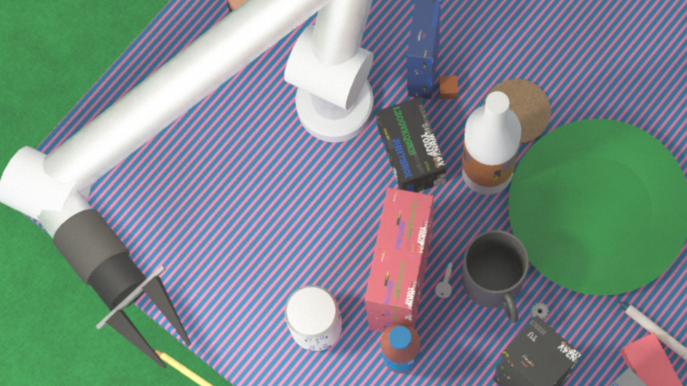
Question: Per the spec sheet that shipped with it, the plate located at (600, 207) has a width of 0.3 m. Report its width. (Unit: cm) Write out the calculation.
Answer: True size = 30.0 cm (given)
So the width is 30.0 cm.
